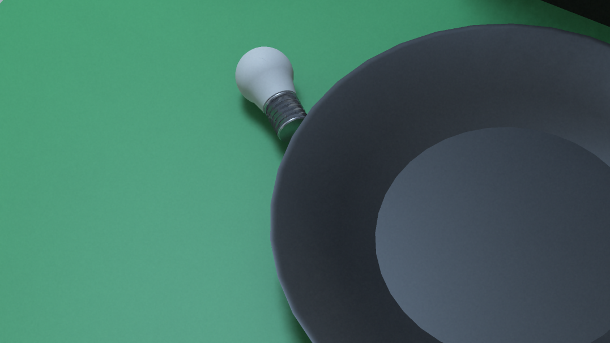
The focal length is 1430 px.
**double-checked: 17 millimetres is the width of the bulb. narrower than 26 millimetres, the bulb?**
yes

